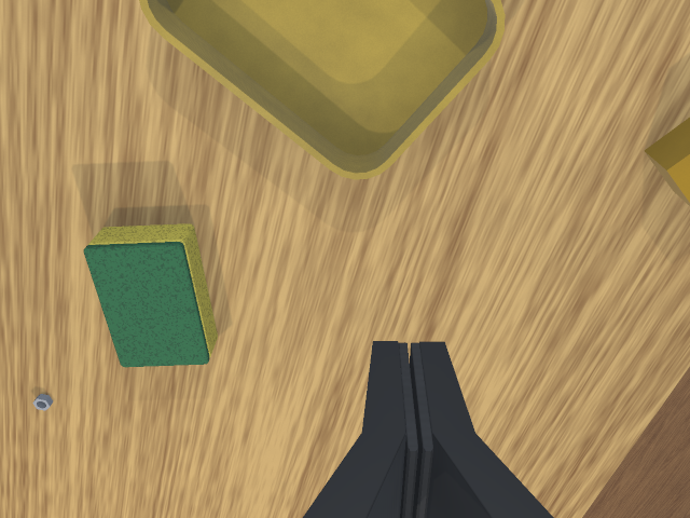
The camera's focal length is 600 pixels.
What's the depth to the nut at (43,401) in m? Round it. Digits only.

0.55

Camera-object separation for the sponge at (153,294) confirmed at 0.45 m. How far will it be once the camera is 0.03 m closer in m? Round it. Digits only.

0.42

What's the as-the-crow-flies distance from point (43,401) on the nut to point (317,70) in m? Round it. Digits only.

0.38

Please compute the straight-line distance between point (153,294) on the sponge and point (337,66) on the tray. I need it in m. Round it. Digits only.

0.21

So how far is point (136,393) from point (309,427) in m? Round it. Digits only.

0.16

